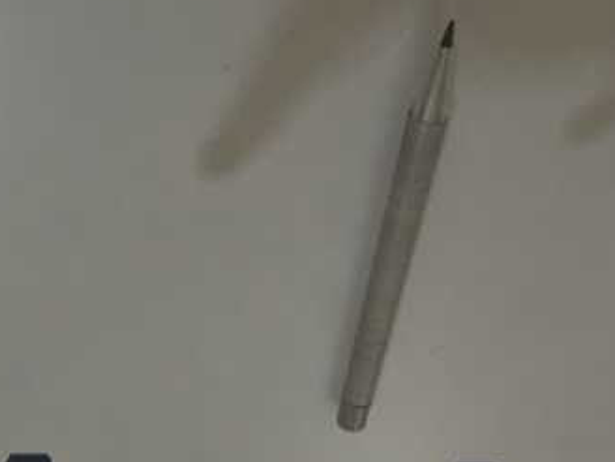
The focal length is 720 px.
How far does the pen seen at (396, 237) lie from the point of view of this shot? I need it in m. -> 0.182 metres.
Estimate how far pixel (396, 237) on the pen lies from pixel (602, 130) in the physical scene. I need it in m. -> 0.06 metres.
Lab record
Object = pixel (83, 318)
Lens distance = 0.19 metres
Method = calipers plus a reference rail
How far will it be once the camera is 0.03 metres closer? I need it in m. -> 0.16 metres.
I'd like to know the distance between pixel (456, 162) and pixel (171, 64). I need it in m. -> 0.073 metres.
